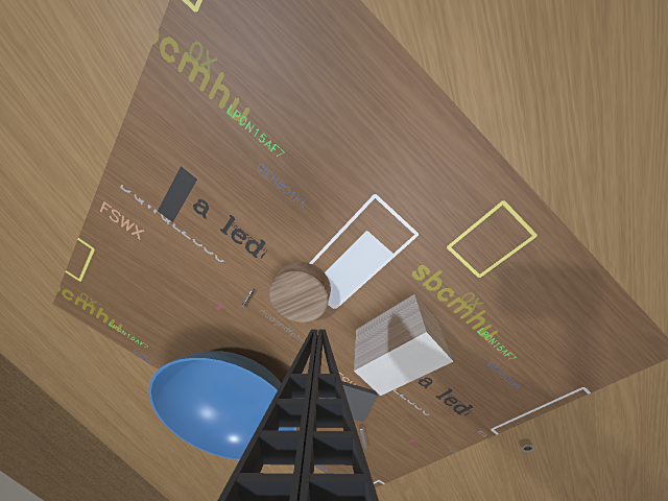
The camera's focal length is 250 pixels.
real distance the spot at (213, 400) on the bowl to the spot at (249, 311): 6 in.
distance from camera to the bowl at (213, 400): 13 in.
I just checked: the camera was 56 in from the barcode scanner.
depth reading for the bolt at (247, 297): 10 in.
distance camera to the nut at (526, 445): 12 in.
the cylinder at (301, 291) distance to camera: 9 in.
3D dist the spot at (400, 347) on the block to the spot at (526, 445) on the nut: 10 in.
